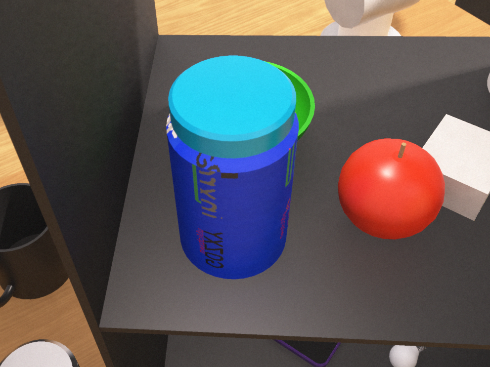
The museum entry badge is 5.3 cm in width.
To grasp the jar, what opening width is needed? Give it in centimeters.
about 6.1 cm
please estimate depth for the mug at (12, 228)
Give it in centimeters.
about 68.8 cm
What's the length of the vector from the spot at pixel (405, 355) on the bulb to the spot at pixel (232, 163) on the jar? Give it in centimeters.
about 39.8 cm
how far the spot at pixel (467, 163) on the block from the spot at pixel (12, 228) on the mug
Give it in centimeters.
about 51.9 cm
